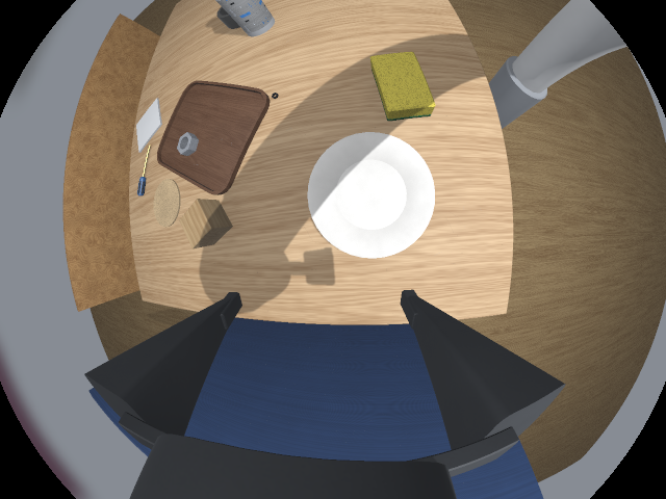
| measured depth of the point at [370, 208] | 288 mm |
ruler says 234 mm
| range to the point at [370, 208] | 234 mm |
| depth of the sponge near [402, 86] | 183 mm |
